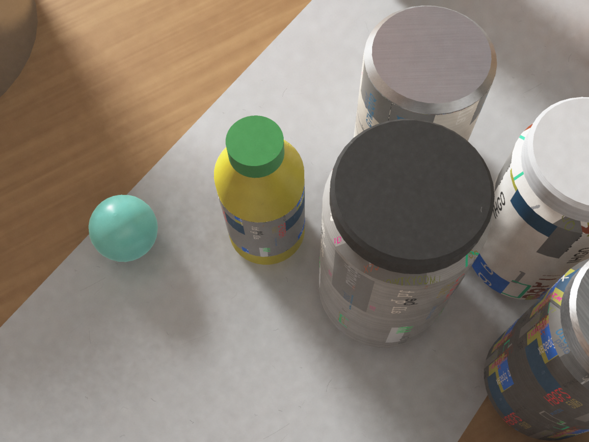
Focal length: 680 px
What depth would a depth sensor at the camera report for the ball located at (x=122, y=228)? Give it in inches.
about 16.3 inches
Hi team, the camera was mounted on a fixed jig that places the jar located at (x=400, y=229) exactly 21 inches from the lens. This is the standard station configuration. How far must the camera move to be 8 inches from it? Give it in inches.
13 inches
